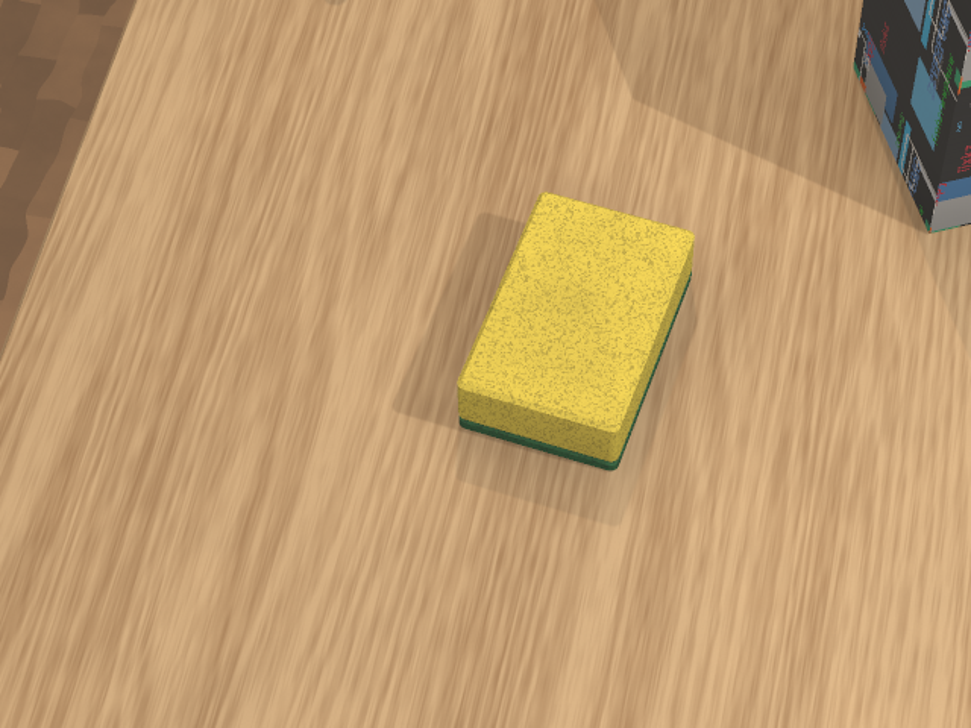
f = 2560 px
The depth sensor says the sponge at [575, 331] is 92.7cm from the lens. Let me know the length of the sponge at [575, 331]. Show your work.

Depth ≈ 92.7 cm (your figure)
Opposite edges: (529, 446), (619, 213)
Size in the image = √((619 − 529)² + (446 − 213)²) = 250 px
Actual size = depth × size in the image ÷ focal length = 92.7 × 250 ÷ 2560 = 9.1 cm
